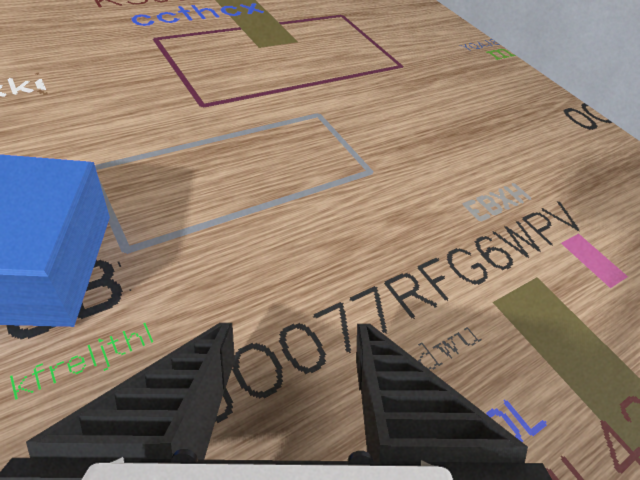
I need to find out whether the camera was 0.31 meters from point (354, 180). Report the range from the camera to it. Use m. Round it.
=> 0.23
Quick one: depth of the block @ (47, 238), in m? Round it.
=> 0.14
